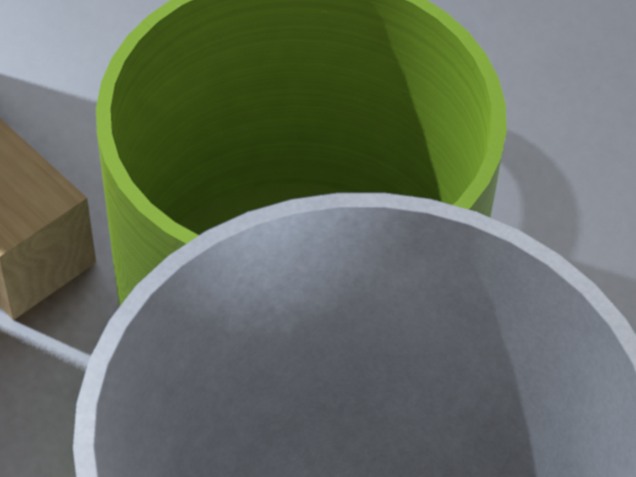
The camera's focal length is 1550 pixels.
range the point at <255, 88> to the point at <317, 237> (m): 0.118
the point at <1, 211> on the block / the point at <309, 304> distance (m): 0.121
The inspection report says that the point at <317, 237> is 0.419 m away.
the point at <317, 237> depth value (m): 0.419
